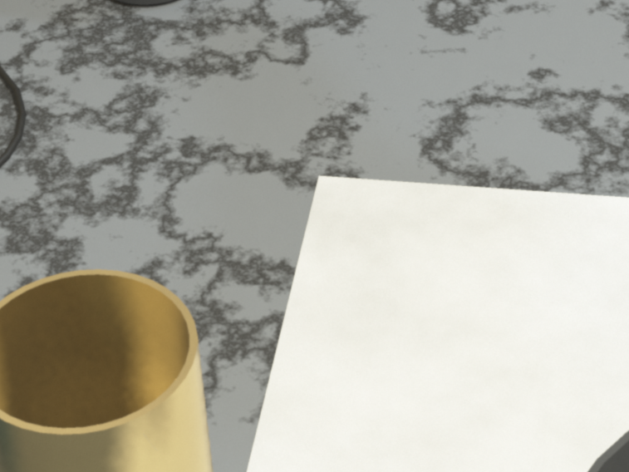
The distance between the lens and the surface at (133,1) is 101.5 cm.
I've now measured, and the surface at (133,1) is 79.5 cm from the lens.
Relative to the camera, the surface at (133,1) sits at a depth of 79.5 cm.
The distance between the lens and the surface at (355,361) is 61.5 cm.
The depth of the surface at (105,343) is 54.2 cm.
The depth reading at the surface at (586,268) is 64.8 cm.
